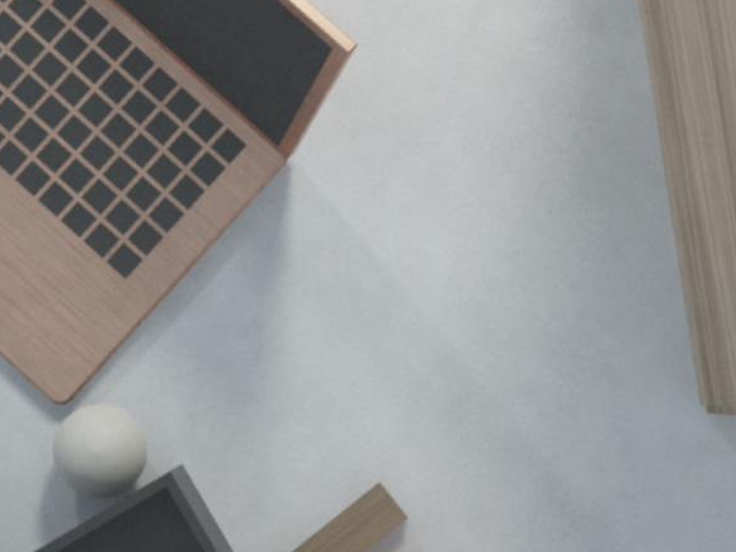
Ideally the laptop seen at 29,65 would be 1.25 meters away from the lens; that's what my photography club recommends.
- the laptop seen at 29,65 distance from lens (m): 1.32
